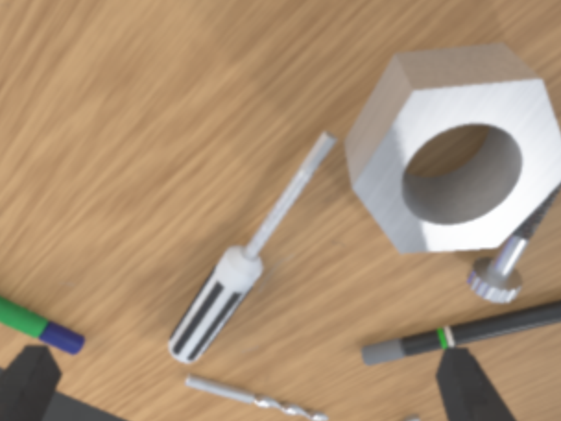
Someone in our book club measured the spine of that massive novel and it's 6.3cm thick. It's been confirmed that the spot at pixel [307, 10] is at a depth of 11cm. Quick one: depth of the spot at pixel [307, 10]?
11cm

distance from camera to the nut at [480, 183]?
12.2cm

